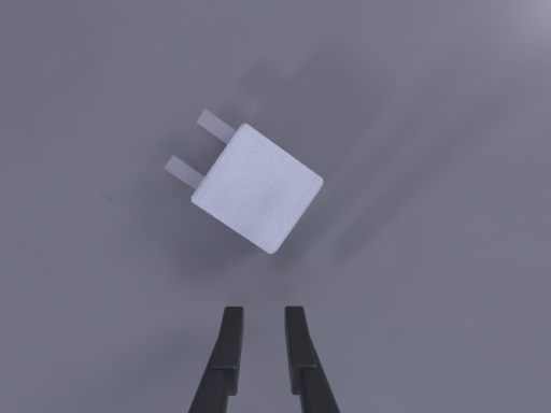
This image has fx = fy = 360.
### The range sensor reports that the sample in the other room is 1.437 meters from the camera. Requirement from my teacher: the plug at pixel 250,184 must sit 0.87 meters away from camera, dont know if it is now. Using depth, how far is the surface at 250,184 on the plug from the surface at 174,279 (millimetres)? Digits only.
59

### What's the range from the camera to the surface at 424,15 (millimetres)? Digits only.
162

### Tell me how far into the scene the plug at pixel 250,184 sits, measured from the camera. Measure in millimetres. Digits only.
136

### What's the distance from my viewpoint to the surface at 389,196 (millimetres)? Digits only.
168

